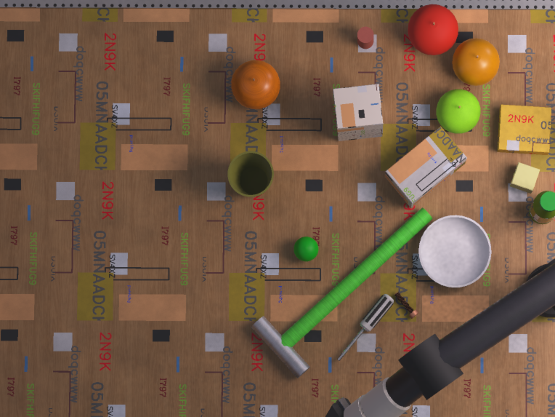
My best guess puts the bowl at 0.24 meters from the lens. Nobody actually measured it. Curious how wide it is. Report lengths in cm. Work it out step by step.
Depth ≈ 289.2 cm
Opposite edges: (419, 251), (490, 251)
Apparent span = 490 - 419 = 71 px
Focal length ≈ 1810 px
Real span = depth × apparent span / focal length = 289.2 × 71 / 1810 = 11.3 cm
